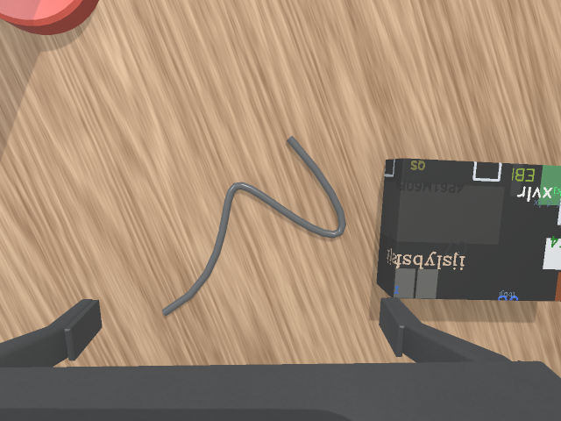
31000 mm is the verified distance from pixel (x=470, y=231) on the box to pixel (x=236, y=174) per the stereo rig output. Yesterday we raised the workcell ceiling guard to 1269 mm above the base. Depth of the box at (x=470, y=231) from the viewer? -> Approx. 272 mm.
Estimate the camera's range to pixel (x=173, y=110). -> Approx. 284 mm.
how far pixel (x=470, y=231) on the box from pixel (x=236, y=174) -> I think there's been a mix-up: it looks like 186 mm, not 31000 mm.
